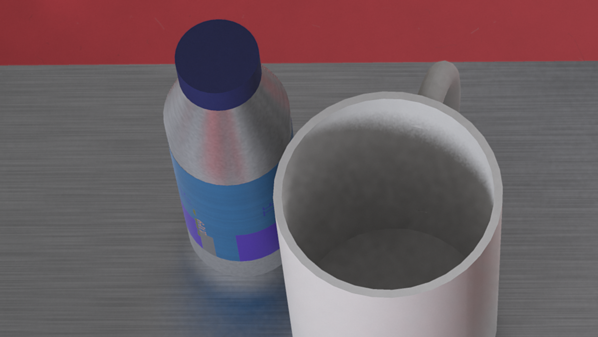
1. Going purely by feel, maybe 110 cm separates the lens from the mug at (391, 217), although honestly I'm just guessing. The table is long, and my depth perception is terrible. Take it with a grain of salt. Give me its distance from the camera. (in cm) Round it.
96
